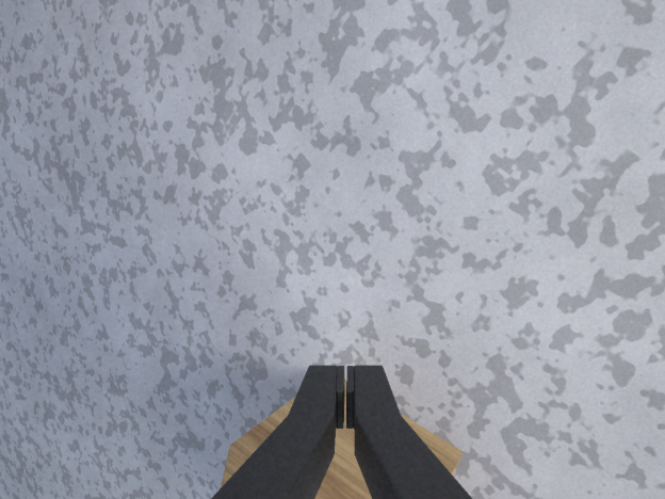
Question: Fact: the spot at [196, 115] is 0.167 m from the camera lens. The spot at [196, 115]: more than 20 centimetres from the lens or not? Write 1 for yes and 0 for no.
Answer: 0

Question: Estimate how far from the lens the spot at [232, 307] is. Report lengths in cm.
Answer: about 17.5 centimetres

